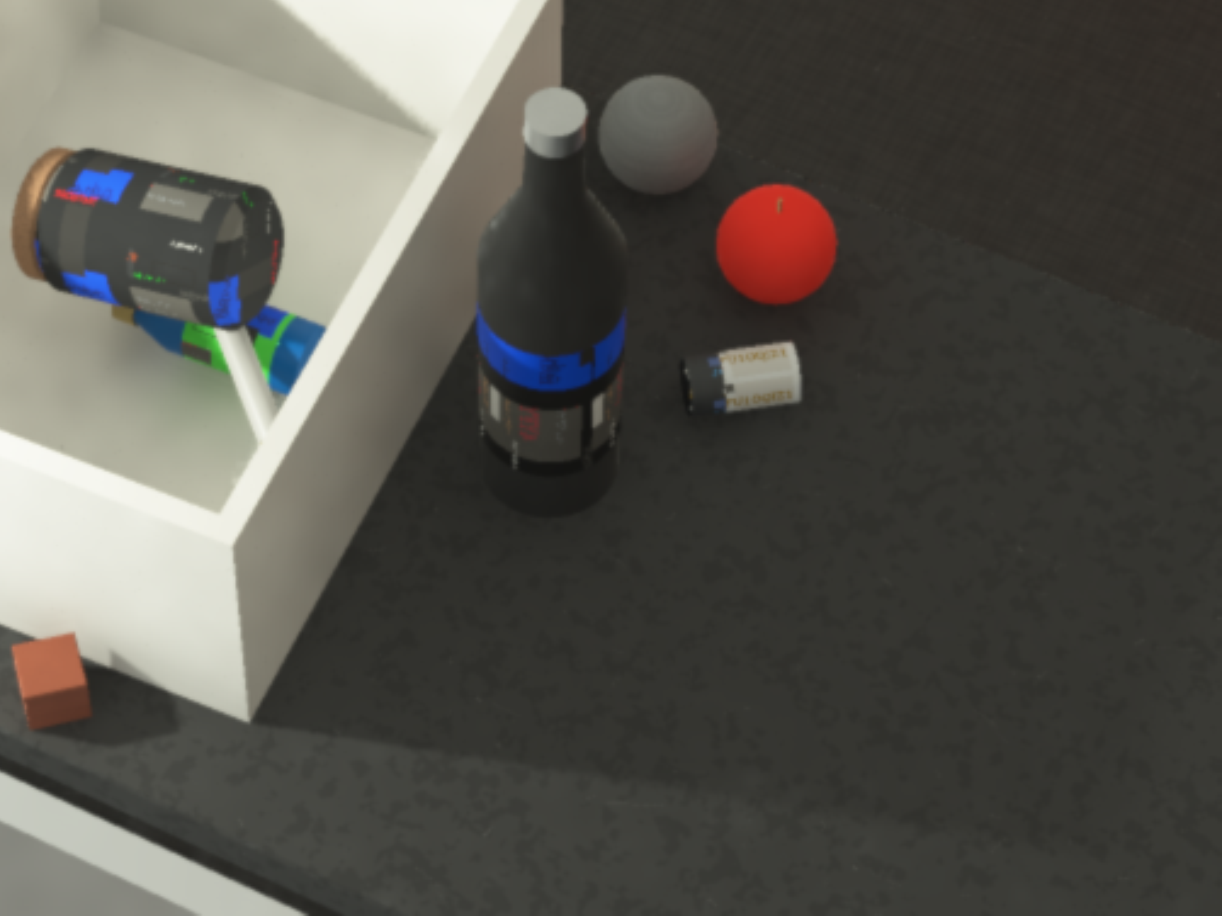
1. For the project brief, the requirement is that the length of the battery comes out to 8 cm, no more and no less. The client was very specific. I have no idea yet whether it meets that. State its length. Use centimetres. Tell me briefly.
6 cm.
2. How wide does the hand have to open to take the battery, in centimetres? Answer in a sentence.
My estimate is 3 cm.
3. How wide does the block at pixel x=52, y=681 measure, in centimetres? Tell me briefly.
Looks like 3 cm.
